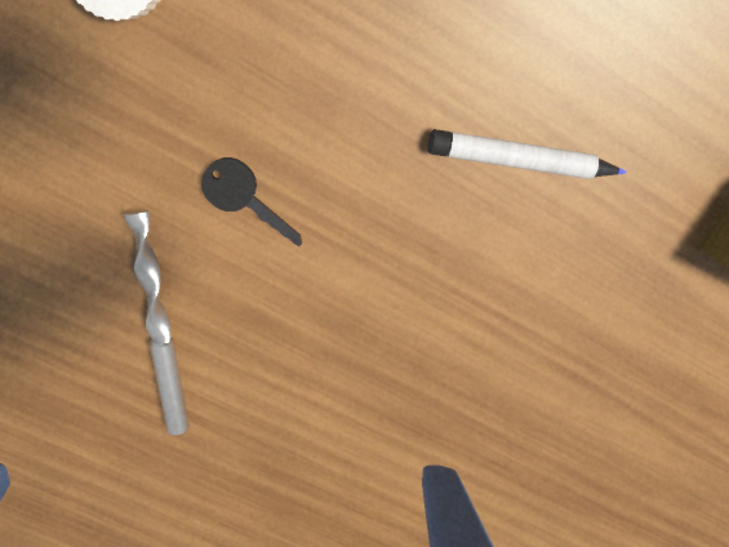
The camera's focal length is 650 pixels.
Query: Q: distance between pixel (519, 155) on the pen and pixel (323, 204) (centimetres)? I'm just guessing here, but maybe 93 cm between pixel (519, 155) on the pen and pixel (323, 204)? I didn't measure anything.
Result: About 8.9 cm, straight-line.
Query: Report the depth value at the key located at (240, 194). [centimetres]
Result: Maybe 29 cm.
